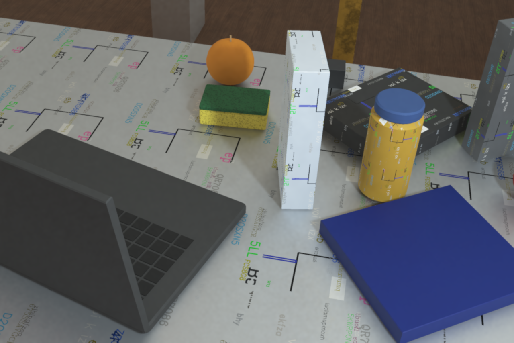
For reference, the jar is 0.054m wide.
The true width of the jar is 0.054m.
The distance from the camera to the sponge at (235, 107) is 0.817m.
